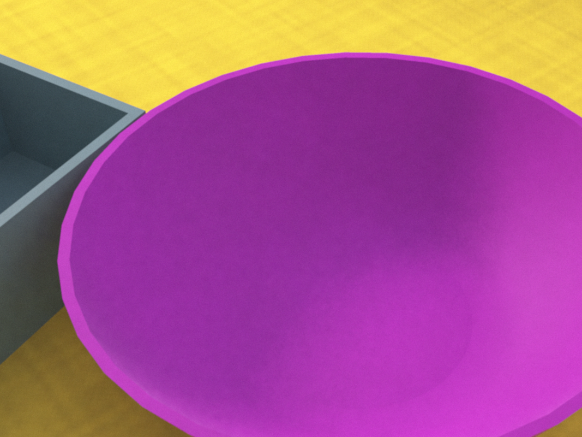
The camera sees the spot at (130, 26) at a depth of 41.2 centimeters.
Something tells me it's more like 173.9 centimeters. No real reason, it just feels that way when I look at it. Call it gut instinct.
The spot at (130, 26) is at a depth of 41.2 centimeters.
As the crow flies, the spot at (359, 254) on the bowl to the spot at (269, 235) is 2.9 centimeters.
